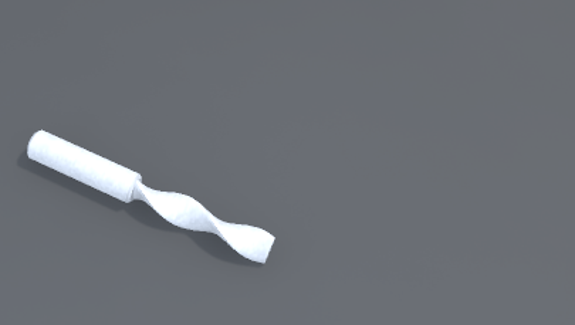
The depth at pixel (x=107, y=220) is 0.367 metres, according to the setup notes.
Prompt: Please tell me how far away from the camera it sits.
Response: That's 0.367 metres.

